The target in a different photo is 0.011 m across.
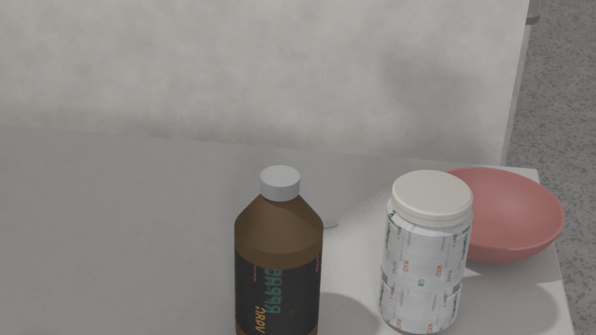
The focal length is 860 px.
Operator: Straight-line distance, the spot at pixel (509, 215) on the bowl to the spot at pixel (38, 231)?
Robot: 0.463 m.
